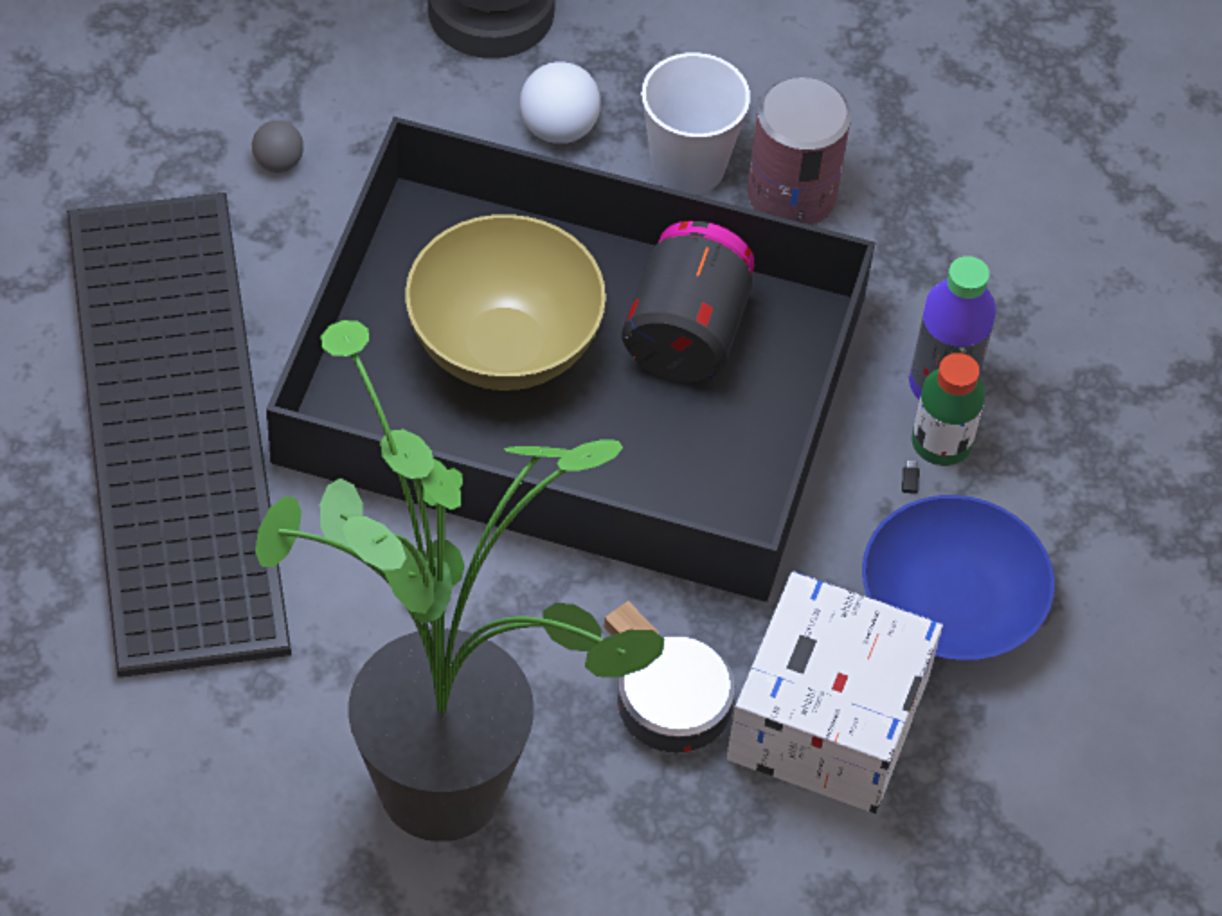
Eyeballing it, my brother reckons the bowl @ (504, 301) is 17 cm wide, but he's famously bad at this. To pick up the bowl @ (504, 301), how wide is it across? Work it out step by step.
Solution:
Distance from the camera ≈ 245.8 cm
Endpoints: (407, 302), (603, 302)
Apparent size = 603 − 407 = 196 px
Focal length ≈ 3130 px
Physical size = distance from the camera × apparent size ÷ focal length = 245.8 × 196 ÷ 3130 = 15.4 cm
